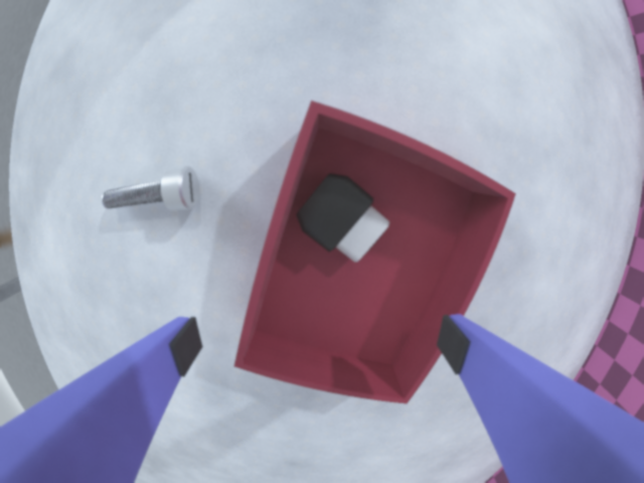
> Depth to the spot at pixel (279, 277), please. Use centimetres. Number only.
12
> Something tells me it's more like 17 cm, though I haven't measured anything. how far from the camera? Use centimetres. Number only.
12
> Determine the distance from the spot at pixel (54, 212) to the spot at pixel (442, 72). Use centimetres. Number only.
24.4
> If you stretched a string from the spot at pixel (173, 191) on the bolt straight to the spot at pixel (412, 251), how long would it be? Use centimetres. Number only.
10.7
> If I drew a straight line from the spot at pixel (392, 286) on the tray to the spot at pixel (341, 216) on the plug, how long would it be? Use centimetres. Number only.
4.5
